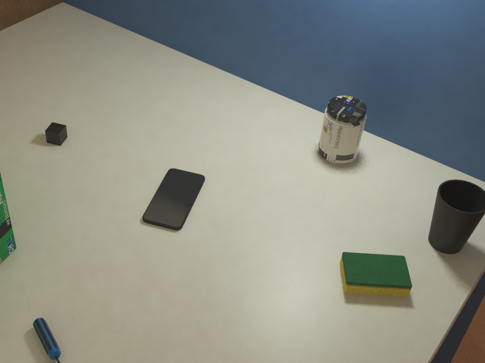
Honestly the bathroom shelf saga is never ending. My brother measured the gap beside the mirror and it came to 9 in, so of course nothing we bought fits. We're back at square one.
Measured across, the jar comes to 3 in.
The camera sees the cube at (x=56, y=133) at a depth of 50 in.
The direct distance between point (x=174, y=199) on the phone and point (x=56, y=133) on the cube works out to 11 in.
